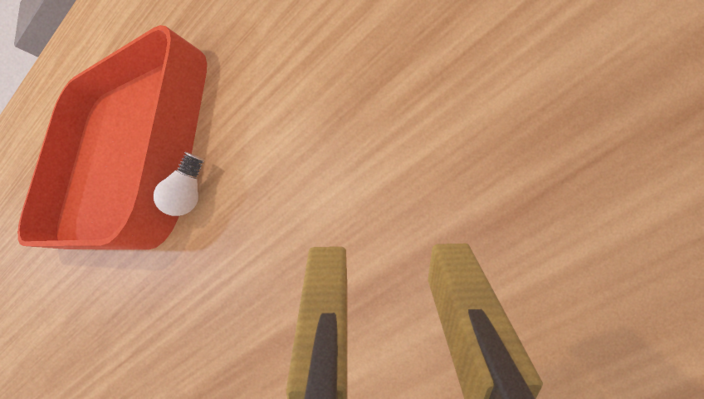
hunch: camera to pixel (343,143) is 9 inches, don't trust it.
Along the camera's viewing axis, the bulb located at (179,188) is 7.9 inches out.
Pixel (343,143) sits 6.6 inches from the camera.
